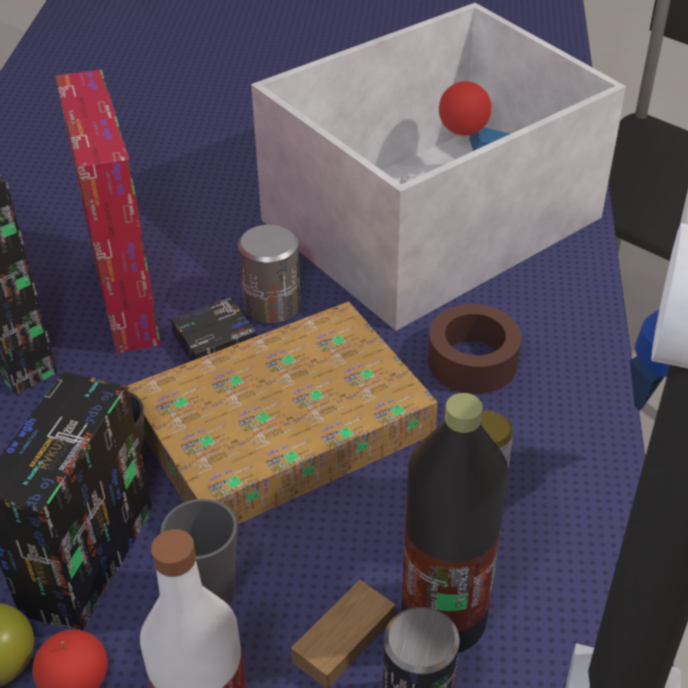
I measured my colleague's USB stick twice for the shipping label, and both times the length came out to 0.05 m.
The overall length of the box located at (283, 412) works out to 0.3 m.
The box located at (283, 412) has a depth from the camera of 1.23 m.
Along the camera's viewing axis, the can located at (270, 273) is 1.36 m out.
